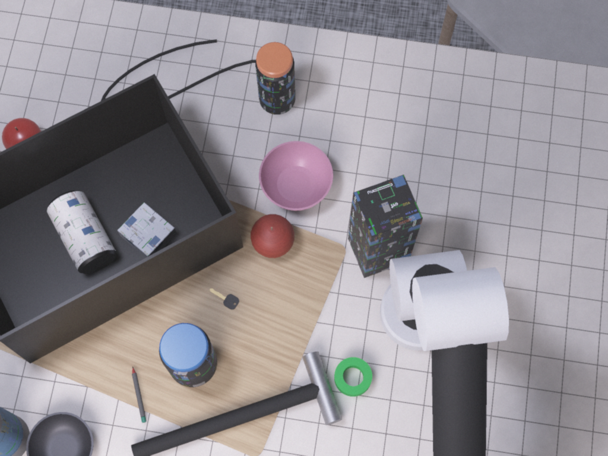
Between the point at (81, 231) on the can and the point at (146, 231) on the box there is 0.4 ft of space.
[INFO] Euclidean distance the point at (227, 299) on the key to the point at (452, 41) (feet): 5.5
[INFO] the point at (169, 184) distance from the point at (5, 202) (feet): 1
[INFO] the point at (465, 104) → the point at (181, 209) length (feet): 2
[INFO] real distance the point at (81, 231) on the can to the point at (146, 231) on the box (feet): 0.4
